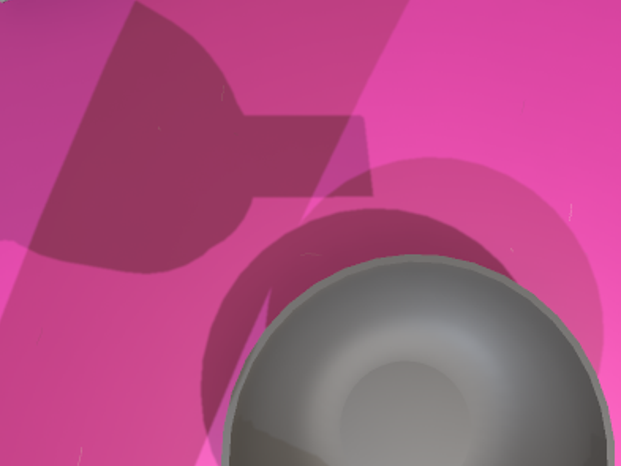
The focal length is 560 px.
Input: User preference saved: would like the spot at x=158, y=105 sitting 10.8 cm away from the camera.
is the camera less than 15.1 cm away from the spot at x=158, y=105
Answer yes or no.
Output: No
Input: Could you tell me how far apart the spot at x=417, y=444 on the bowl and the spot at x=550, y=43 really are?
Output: 20.8 cm
